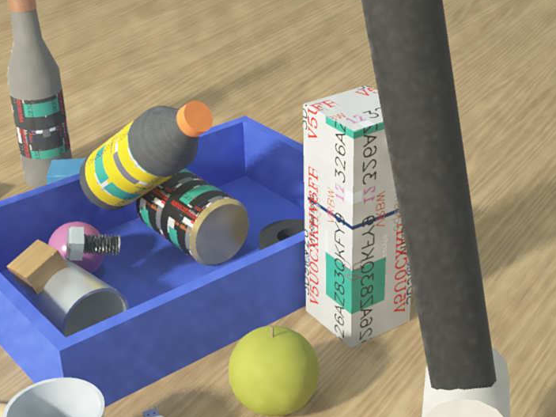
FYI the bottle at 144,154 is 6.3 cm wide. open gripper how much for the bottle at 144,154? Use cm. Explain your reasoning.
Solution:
Real span ≈ 6.3 cm (as stated)
So the width is 6.3 cm.
